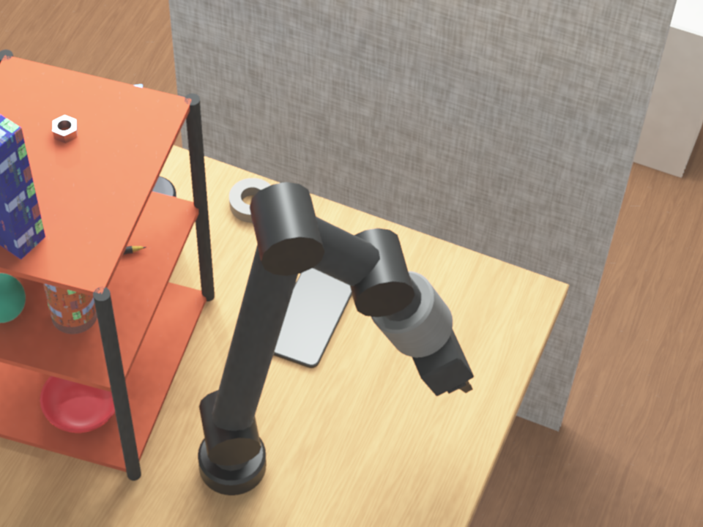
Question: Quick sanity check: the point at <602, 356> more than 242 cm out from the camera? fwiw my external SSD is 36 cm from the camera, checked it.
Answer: yep

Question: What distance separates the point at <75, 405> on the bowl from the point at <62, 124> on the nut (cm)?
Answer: 41 cm

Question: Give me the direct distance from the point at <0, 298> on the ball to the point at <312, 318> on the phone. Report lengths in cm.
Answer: 45 cm

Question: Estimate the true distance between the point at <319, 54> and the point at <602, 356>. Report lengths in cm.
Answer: 98 cm

